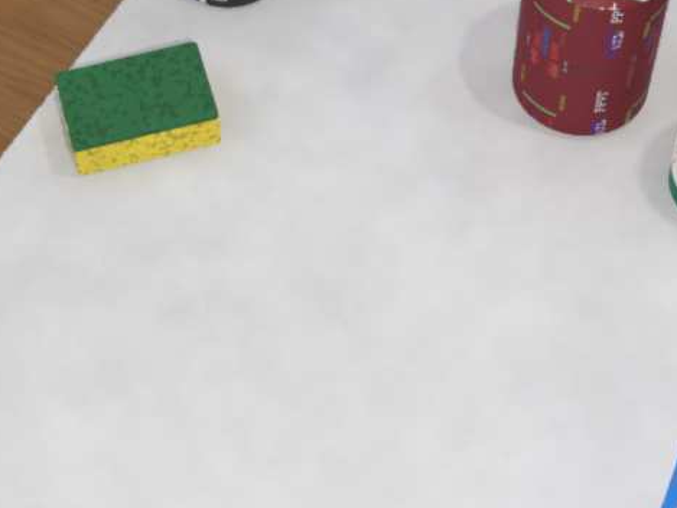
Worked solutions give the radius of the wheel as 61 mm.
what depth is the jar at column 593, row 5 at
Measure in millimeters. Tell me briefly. Close to 1029 mm.
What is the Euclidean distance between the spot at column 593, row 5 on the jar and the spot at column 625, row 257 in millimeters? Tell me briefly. Around 156 mm.
